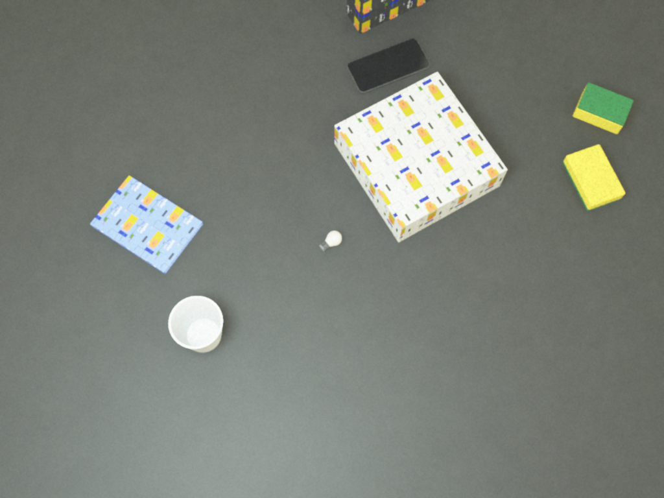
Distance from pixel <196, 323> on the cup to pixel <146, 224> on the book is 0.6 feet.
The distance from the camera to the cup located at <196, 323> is 4.2 feet.
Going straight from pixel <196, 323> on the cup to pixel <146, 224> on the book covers 0.6 feet.
